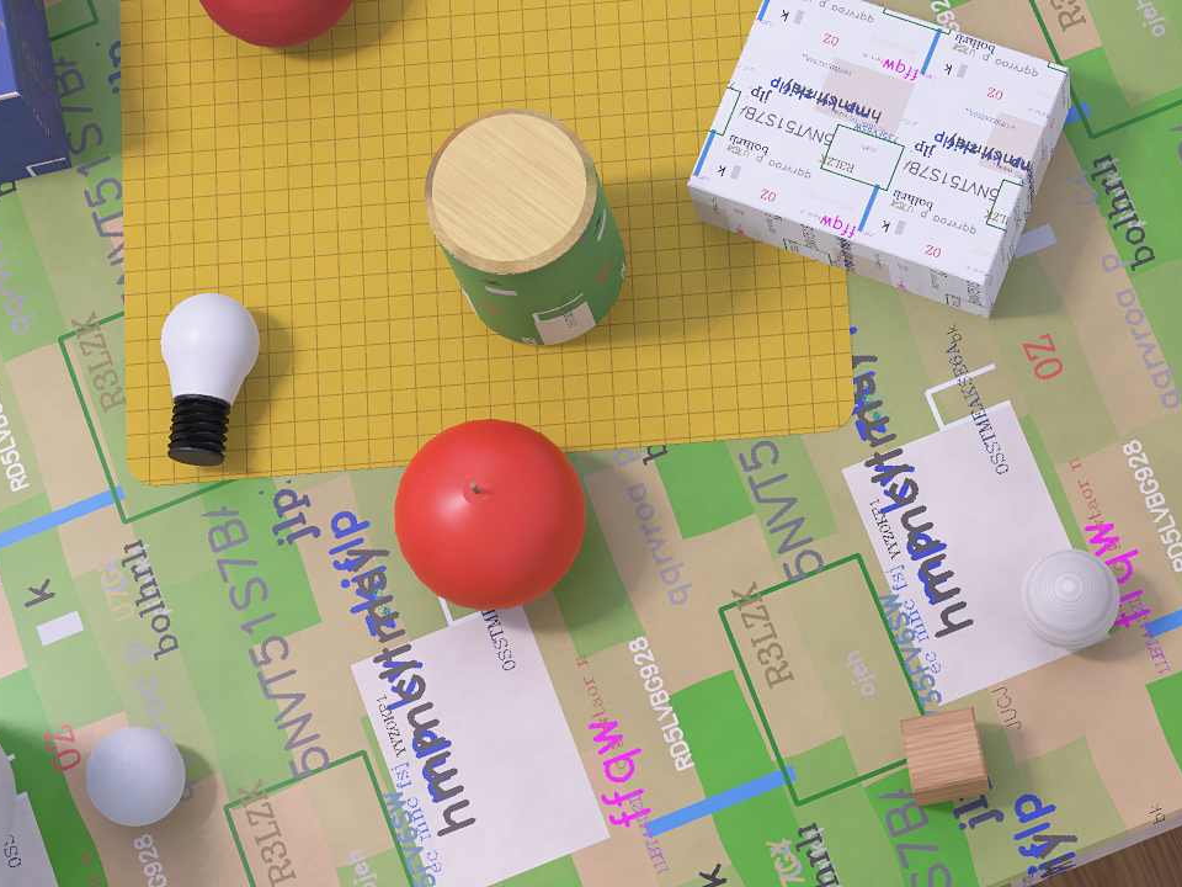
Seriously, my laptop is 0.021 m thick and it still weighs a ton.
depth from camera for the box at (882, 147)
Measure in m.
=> 1.85
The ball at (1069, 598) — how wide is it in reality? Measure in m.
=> 0.04
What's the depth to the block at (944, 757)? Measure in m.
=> 1.79
